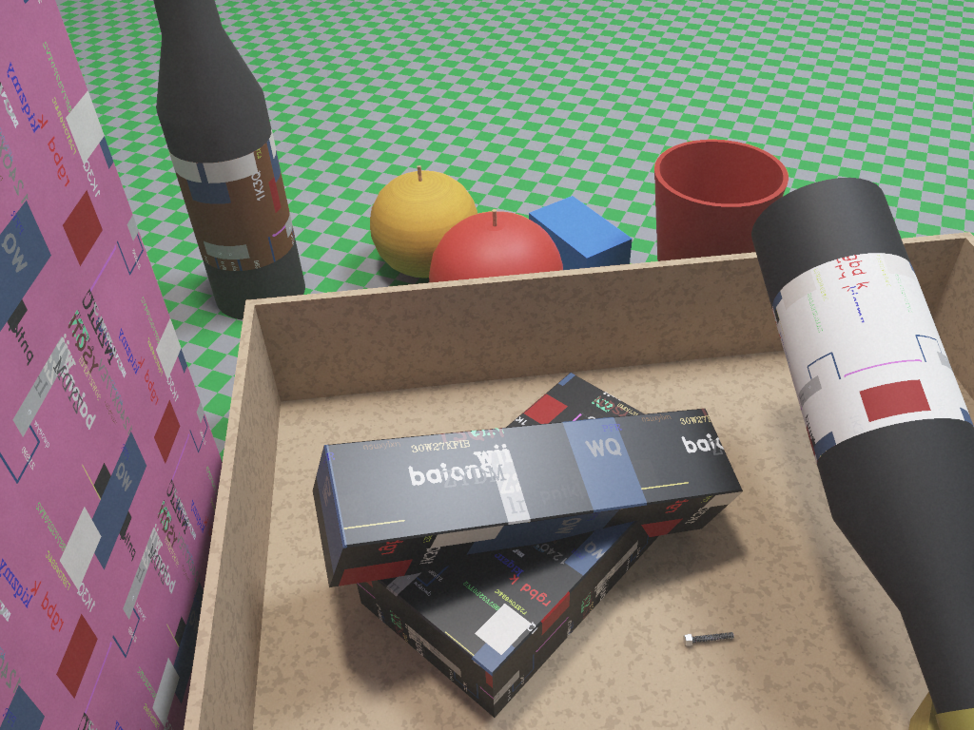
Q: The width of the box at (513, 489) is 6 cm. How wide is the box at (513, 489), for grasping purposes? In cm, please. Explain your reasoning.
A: Actual span ≈ 6.0 cm (given)
So the width is 6.0 cm.
